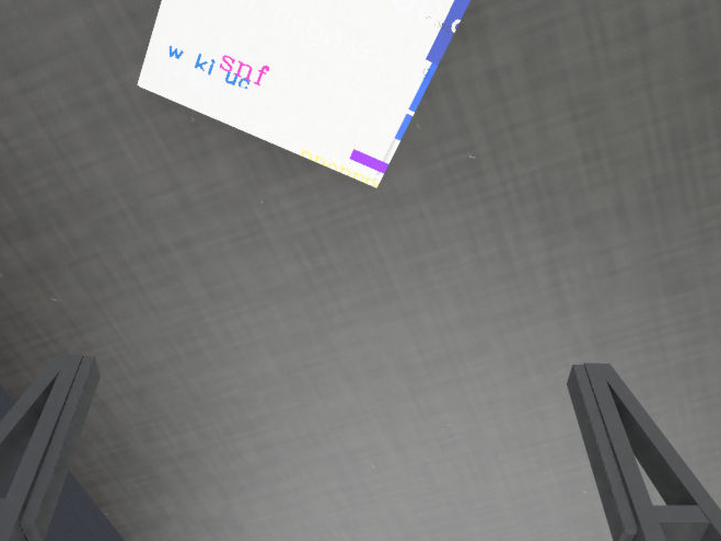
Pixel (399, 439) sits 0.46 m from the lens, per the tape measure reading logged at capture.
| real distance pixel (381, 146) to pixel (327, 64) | 0.045 m. |
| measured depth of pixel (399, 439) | 0.46 m. |
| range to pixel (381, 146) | 0.353 m. |
